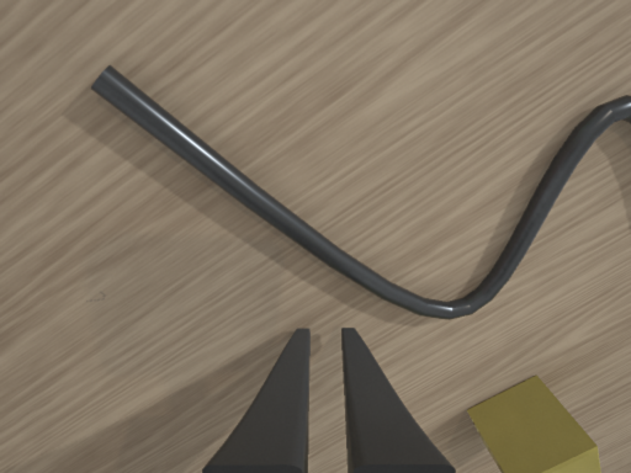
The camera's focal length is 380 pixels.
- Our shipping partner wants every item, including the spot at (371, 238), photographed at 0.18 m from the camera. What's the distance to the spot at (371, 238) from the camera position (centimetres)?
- 12.5 cm
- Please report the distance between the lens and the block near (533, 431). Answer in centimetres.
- 17 cm
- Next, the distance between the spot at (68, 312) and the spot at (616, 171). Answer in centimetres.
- 18.7 cm
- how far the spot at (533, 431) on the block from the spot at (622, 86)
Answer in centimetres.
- 14.3 cm
